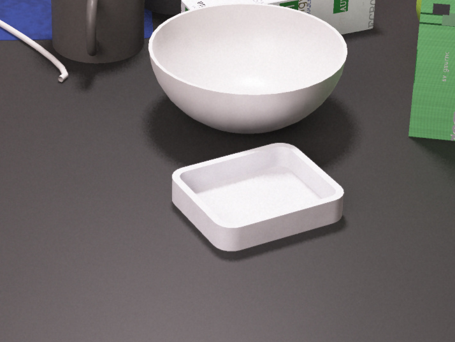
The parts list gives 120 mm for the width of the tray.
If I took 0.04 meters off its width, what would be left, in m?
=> 0.08
